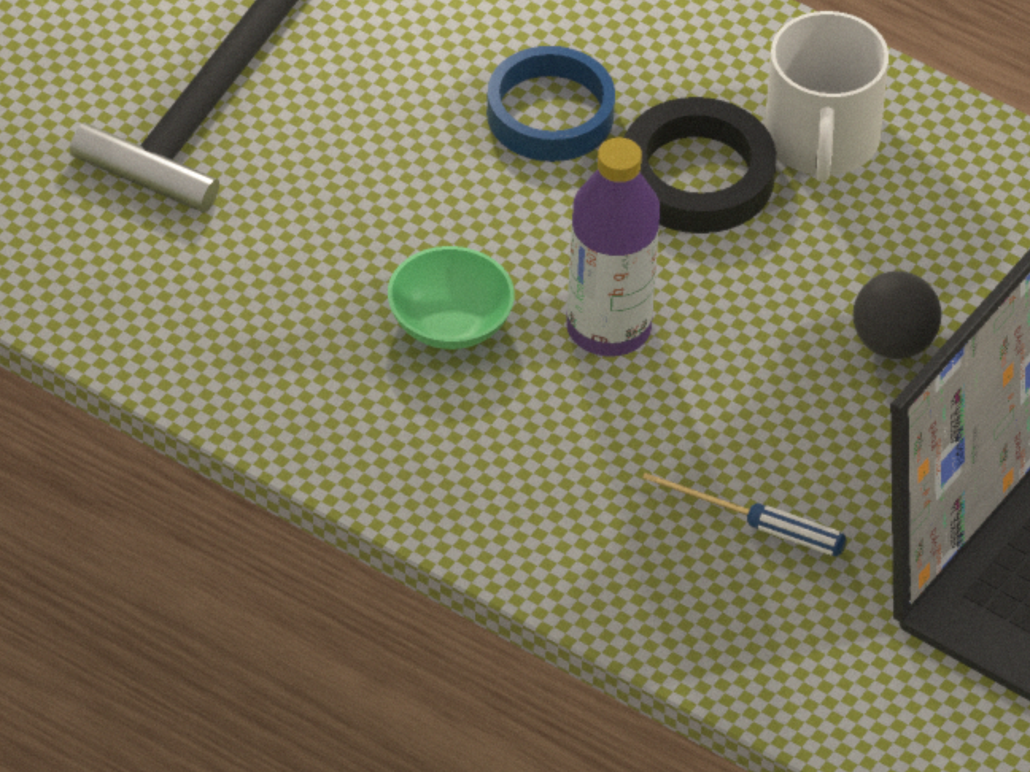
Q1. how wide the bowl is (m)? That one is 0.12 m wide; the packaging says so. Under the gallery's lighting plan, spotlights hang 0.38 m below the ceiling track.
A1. 0.12 m

